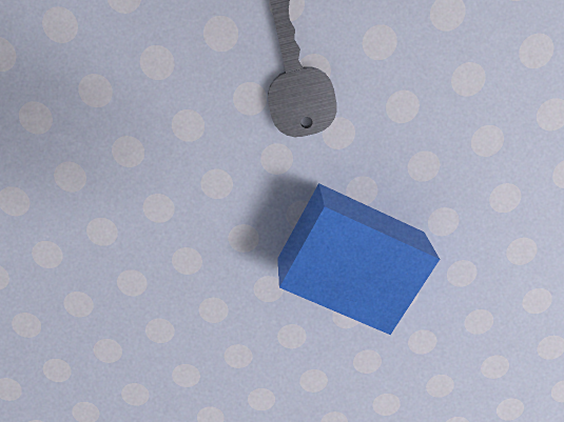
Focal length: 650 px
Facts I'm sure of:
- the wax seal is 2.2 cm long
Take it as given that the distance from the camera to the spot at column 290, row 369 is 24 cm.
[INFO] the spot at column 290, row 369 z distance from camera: 24 cm
